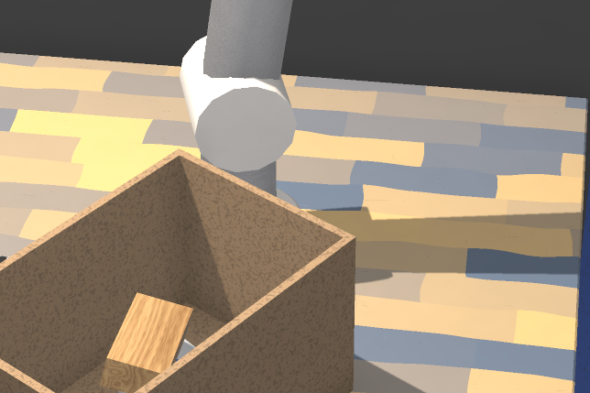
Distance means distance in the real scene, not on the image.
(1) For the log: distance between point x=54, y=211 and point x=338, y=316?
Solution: 0.41 meters
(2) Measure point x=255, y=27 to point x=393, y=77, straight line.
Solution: 0.43 meters
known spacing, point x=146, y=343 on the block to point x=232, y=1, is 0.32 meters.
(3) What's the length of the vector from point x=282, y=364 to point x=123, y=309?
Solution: 0.2 meters
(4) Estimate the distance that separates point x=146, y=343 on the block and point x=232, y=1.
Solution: 0.32 meters
